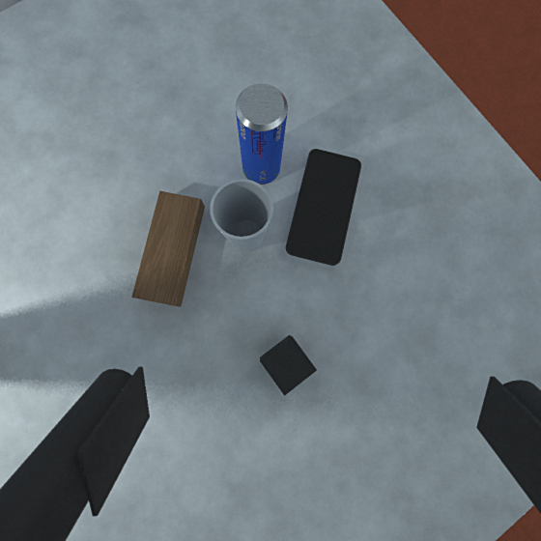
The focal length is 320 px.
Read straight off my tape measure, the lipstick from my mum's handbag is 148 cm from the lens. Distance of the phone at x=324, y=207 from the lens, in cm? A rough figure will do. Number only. 43
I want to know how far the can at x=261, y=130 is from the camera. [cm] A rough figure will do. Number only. 32
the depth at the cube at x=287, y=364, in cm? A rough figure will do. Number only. 36
